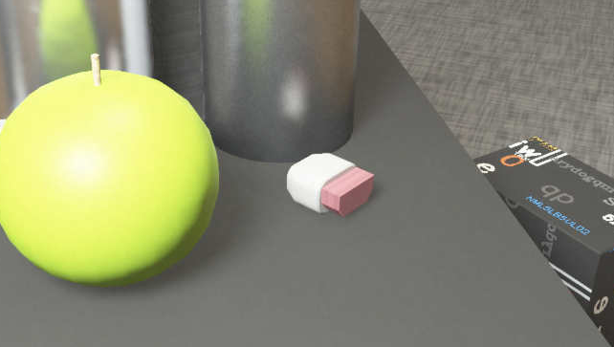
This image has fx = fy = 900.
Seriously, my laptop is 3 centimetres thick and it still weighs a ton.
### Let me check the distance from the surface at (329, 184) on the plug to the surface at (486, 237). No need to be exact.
7 centimetres

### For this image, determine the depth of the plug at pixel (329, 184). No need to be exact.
36 centimetres

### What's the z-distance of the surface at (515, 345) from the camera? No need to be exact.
30 centimetres

